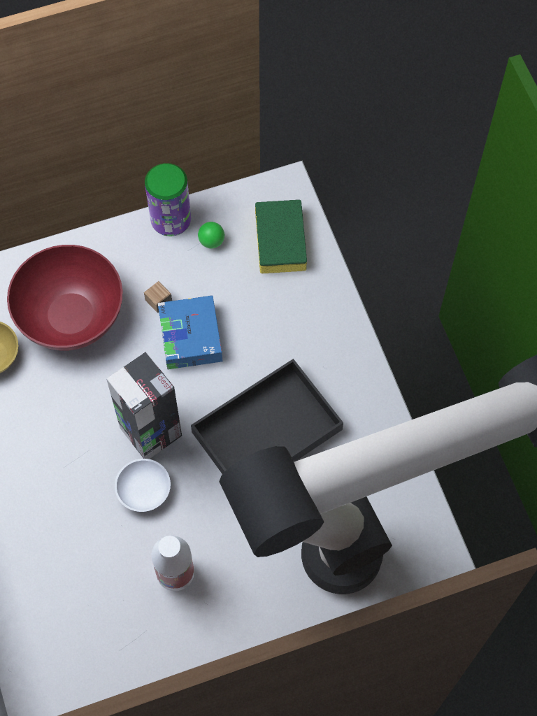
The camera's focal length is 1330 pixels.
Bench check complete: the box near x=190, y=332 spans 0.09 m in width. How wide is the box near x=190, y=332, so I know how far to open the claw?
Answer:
0.09 m wide.
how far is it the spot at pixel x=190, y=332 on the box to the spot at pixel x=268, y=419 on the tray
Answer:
I get 0.19 m.
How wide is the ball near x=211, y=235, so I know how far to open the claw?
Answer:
0.04 m
